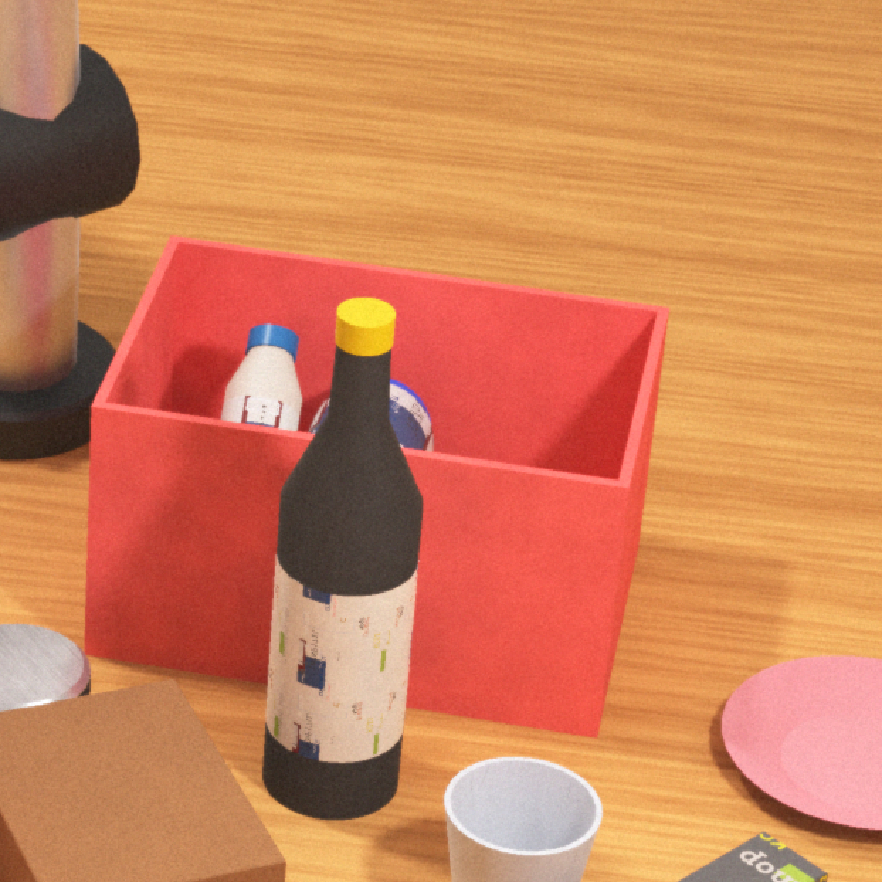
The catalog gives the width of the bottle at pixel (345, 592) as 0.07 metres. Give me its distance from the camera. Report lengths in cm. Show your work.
Actual span ≈ 7.0 cm (given)
Opposite edges: (276, 552), (418, 564)
Span in pixels = √((418 - 276)² + (564 - 552)²) = 143 px
Focal length ≈ 3720 px
Depth = focal length · actual span / span in pixels = 3720 · 7.0 / 143 = 182.1 cm
